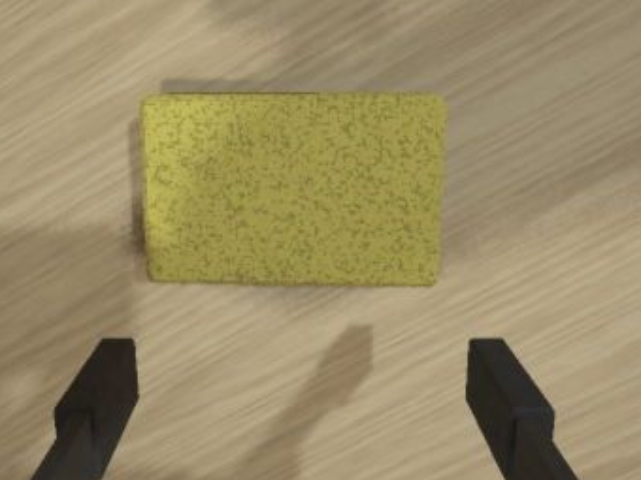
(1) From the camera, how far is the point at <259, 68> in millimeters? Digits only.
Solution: 195
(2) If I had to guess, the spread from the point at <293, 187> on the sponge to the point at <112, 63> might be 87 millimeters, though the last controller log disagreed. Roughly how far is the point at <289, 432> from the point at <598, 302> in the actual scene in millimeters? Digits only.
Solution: 136
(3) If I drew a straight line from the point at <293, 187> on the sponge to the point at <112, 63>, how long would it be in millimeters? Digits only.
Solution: 88
